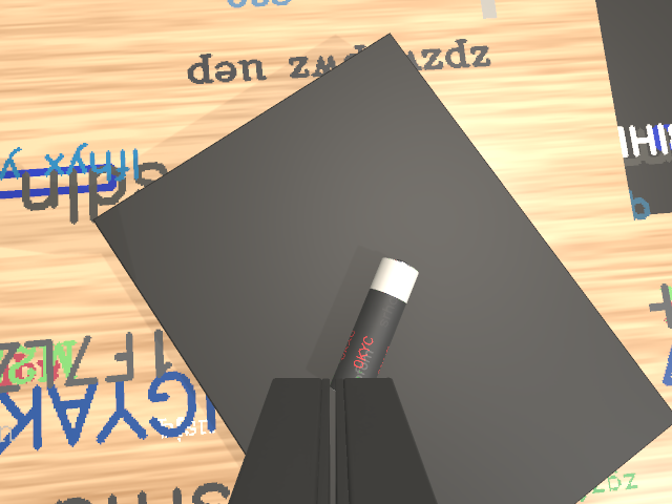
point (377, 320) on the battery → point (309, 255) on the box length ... 37 millimetres
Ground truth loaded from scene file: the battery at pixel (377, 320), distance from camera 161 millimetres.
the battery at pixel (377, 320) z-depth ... 161 millimetres
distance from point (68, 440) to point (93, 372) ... 28 millimetres
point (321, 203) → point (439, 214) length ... 45 millimetres
